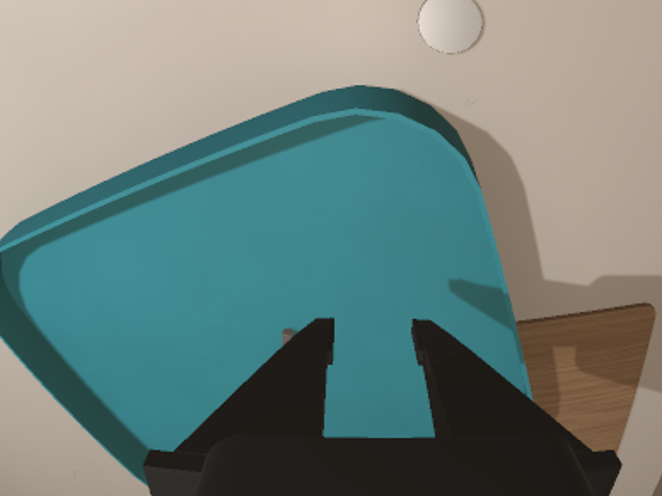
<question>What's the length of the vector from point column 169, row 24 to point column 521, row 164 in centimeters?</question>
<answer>15</answer>
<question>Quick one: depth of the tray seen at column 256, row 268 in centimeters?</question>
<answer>24</answer>
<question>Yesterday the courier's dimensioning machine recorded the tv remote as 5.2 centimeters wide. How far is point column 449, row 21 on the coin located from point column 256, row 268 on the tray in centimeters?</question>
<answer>13.5</answer>
